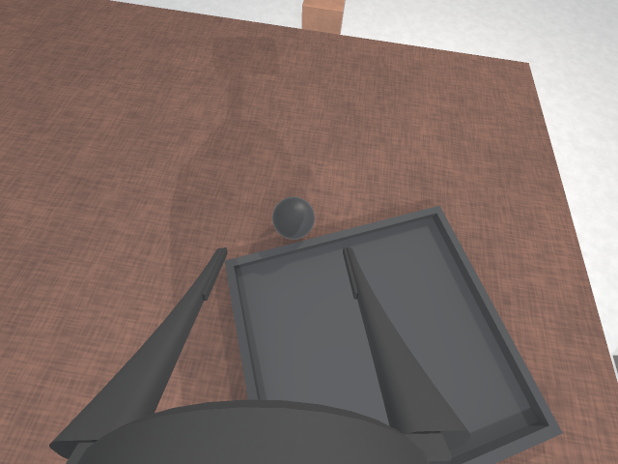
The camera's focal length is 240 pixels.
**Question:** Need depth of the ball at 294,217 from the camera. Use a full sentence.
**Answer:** The distance from the camera to the ball at 294,217 is 8.9 in.

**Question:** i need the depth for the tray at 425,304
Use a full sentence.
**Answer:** The tray at 425,304 has a depth from the camera of 9.4 in.

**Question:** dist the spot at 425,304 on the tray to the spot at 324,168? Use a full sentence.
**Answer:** As the crow flies, the spot at 425,304 on the tray to the spot at 324,168 is 7.3 in.

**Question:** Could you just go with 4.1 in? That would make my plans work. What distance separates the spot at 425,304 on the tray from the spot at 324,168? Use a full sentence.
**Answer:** The straight-line distance between the spot at 425,304 on the tray and the spot at 324,168 is 7.3 in.

